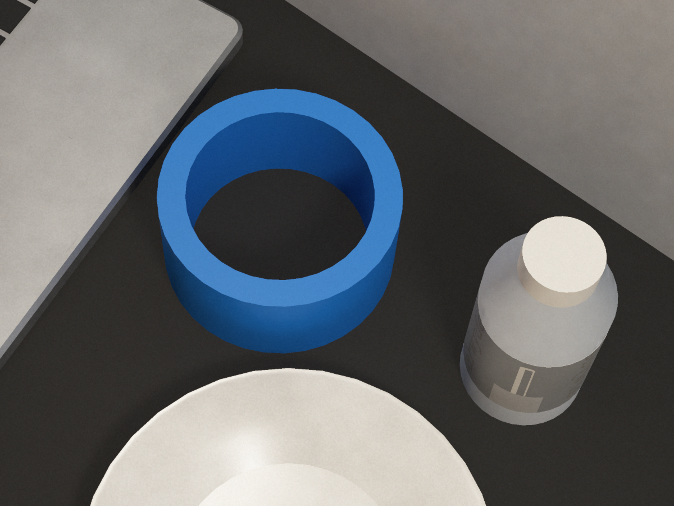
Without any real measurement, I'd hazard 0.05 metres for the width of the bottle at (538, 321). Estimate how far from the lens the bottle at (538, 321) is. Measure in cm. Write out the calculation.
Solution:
Real size: about 5.0 cm
Edge pixels: (478, 291), (600, 348)
Apparent size = sqrt((600 - 478)^2 + (348 - 291)^2) = 135 px
Focal length: about 1590 px
Distance = focal length * real size / apparent size = 1590 * 5.0 / 135 = 58.9 cm
